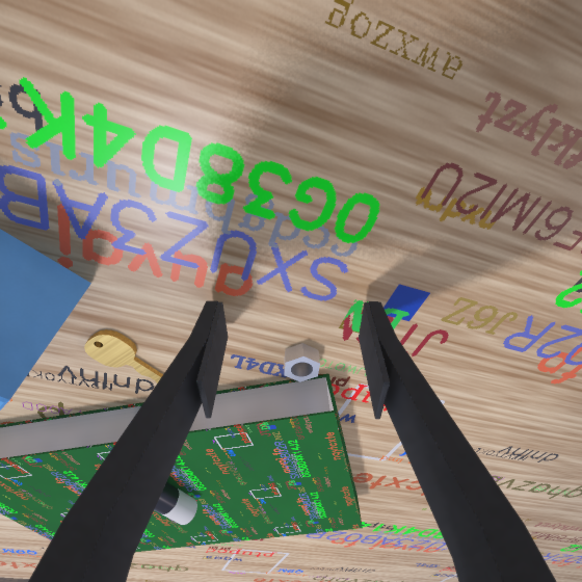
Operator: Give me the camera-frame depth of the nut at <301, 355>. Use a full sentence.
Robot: In camera coordinates, the nut at <301, 355> has a depth of 160 millimetres.
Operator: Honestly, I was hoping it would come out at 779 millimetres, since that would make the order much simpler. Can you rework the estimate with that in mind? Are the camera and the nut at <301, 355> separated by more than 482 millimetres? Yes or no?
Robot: No.
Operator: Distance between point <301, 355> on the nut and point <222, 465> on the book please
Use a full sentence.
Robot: From point <301, 355> on the nut to point <222, 465> on the book it is 83 millimetres.
